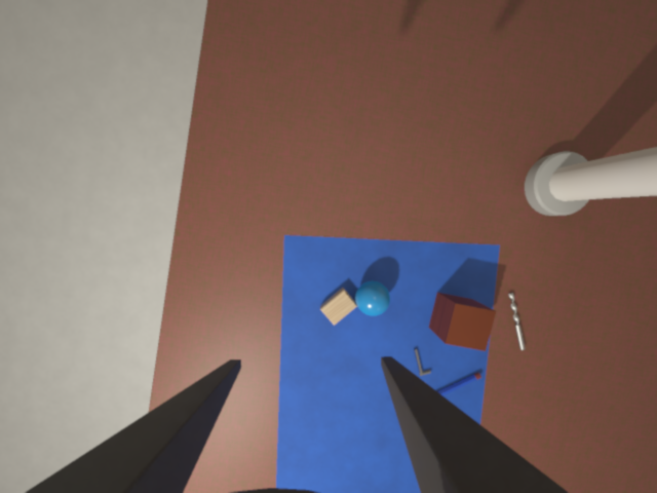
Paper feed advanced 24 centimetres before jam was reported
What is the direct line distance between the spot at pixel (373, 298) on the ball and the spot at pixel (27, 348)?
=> 147 centimetres
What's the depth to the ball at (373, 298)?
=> 36 centimetres
